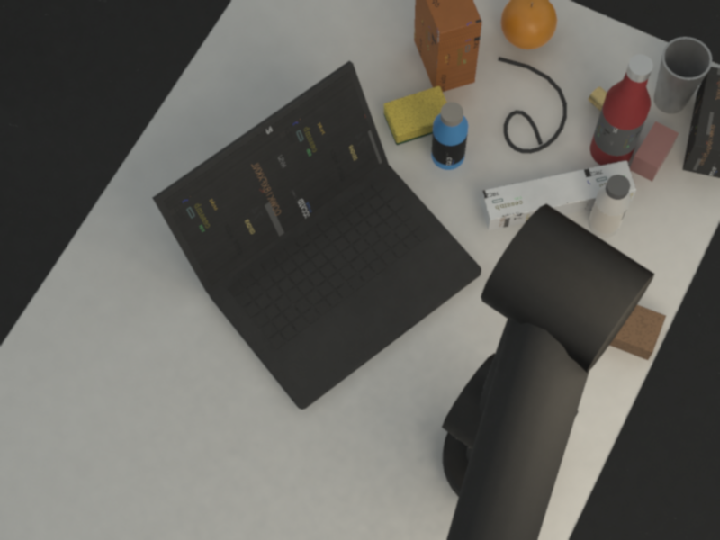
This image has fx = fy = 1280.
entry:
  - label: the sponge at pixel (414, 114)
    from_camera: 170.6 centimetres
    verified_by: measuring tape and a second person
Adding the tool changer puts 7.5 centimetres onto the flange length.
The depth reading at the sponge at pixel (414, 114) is 170.6 centimetres.
